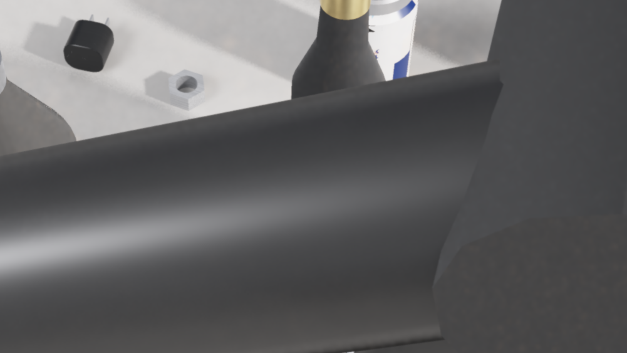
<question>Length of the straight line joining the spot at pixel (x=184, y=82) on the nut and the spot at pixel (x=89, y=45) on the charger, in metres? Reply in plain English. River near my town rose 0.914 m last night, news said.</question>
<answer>I get 0.076 m.</answer>
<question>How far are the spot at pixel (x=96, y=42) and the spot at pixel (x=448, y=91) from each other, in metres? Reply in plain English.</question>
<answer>approx 0.68 m</answer>
